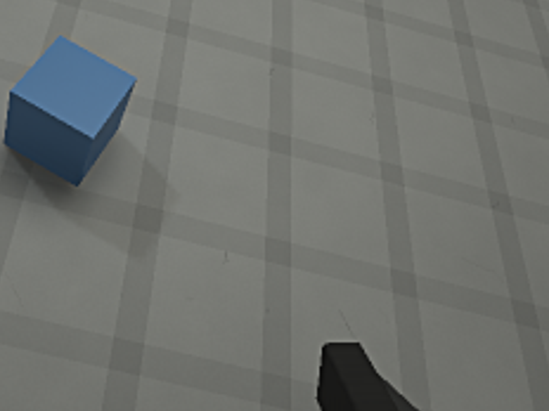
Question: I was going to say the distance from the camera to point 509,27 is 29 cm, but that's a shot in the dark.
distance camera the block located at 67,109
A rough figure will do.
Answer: 17 cm

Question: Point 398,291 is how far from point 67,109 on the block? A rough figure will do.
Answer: 12 cm

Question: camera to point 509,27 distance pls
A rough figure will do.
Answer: 33 cm

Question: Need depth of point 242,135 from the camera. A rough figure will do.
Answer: 23 cm

